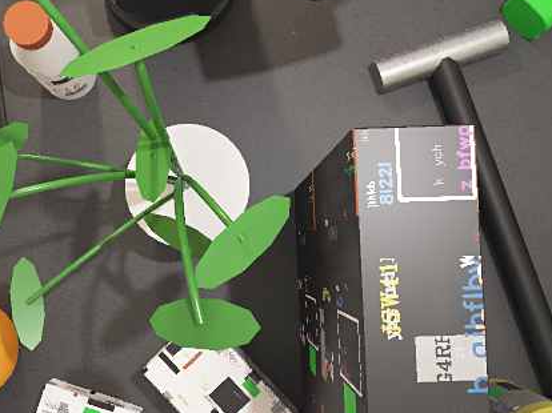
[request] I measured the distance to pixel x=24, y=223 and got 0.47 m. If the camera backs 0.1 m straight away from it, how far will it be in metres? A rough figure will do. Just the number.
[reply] 0.57
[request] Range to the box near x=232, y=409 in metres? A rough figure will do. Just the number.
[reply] 0.42
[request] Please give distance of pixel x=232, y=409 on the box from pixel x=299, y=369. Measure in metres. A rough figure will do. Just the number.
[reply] 0.07
